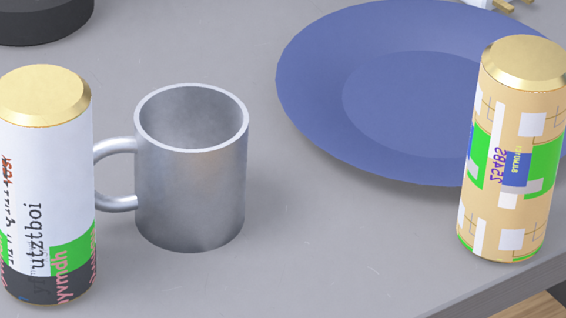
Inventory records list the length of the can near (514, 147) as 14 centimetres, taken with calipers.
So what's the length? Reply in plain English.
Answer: 14 centimetres end to end.
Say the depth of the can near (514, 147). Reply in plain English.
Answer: 89 centimetres from the camera.
